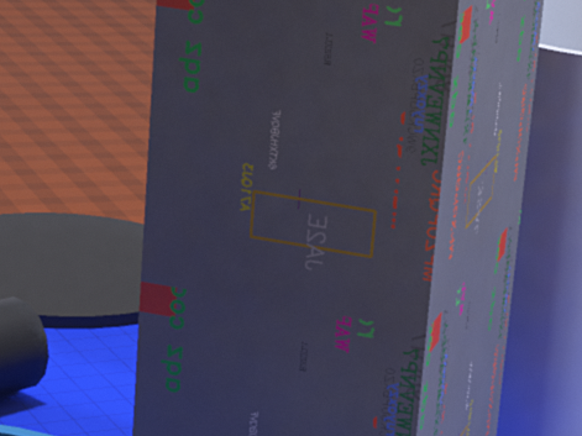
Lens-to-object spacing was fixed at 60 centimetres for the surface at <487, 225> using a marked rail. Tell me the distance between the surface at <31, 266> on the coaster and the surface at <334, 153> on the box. Approximately 32.8 centimetres
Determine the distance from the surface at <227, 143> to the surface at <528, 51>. Approximately 11.3 centimetres
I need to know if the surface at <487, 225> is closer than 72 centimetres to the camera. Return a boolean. True
